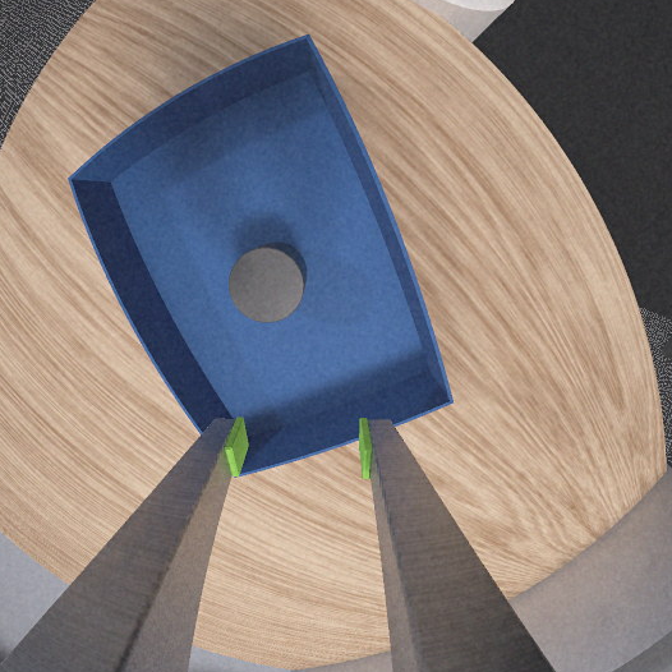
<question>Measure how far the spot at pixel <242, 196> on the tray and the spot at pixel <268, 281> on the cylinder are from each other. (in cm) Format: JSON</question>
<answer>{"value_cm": 5.8}</answer>
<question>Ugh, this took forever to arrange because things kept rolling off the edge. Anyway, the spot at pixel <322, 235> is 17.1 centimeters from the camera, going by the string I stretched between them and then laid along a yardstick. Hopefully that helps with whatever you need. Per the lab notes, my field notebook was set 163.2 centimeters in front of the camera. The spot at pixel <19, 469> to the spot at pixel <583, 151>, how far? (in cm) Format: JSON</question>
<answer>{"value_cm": 104.7}</answer>
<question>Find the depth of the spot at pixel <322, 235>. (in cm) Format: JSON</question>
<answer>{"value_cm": 17.1}</answer>
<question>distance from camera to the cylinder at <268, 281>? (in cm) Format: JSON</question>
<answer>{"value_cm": 14.5}</answer>
